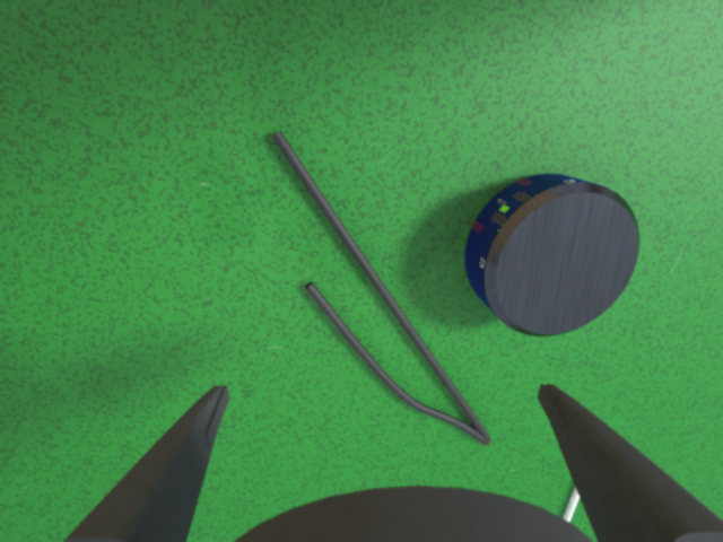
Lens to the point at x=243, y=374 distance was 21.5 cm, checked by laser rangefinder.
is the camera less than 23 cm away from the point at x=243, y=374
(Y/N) Y
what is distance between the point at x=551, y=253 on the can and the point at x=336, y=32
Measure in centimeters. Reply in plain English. I get 12.6 cm.
